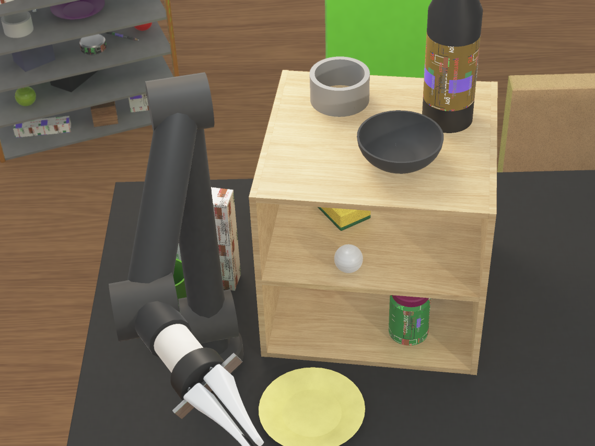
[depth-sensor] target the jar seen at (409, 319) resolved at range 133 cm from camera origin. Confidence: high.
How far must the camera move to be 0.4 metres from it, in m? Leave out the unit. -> 0.93
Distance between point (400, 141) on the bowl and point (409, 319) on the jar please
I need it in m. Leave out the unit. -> 0.22
